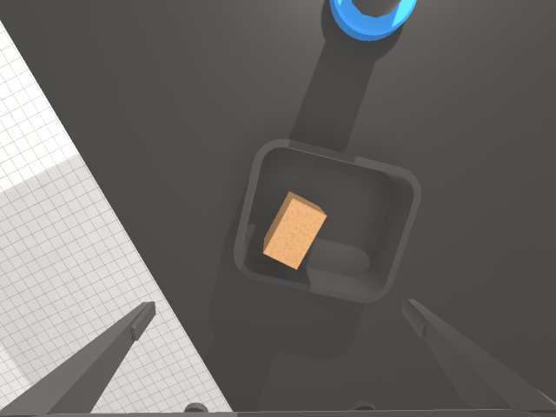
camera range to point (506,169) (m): 0.37
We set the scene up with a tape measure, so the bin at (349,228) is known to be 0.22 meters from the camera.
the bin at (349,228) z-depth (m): 0.22
